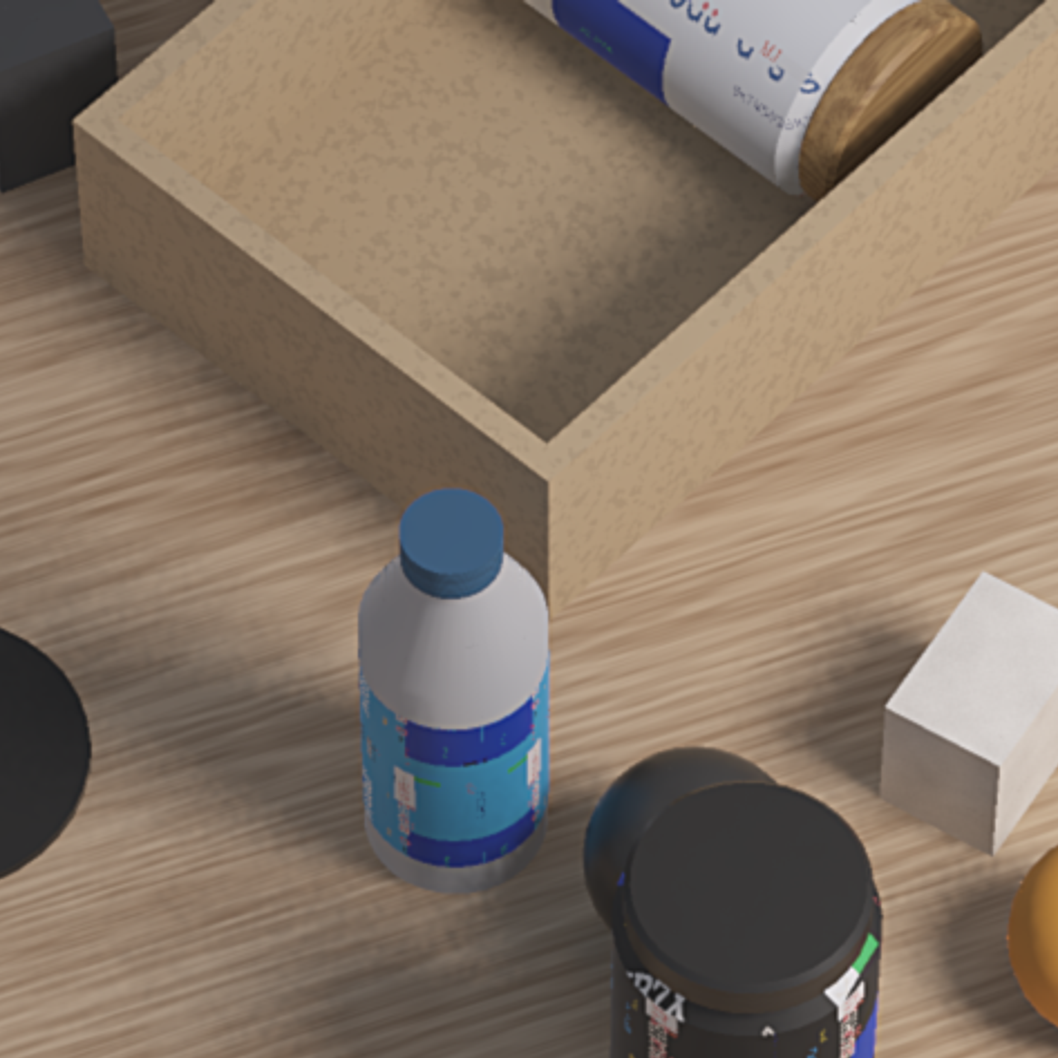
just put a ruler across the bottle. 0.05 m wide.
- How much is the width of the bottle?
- 0.05 m
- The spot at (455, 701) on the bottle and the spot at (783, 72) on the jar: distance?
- ~0.25 m
